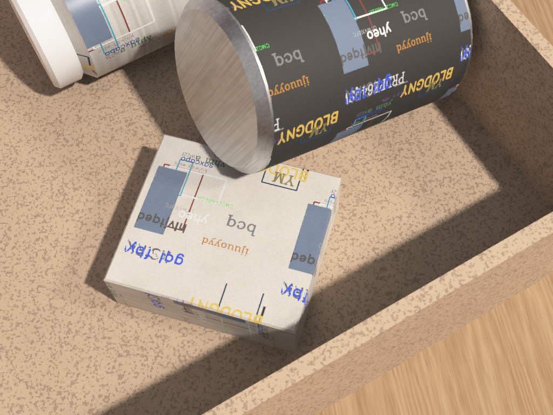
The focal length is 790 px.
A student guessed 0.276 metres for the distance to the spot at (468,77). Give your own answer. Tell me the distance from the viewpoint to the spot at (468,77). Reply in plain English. In camera coordinates, the spot at (468,77) has a depth of 0.374 metres.
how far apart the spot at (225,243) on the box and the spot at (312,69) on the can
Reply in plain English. The segment joining the spot at (225,243) on the box and the spot at (312,69) on the can has a length of 0.082 metres.
